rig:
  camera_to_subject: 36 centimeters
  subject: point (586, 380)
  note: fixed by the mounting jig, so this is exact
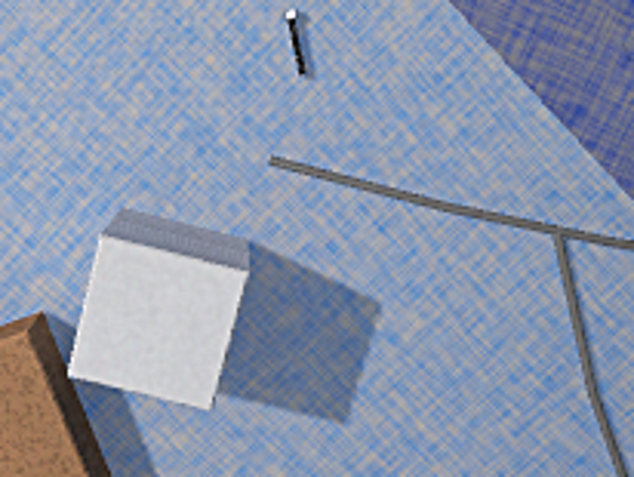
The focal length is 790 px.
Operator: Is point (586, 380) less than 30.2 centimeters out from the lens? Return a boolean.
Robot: False
